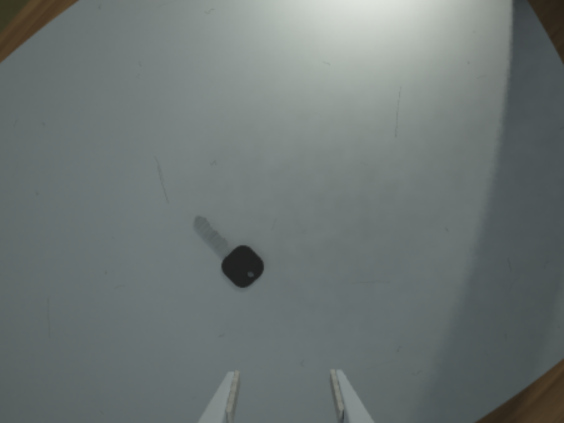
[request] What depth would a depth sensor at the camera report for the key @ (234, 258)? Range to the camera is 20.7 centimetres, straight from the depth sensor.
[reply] From what you told me, 20.7 centimetres.
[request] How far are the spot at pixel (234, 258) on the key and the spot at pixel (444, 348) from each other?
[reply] Straight line: 13.1 centimetres.
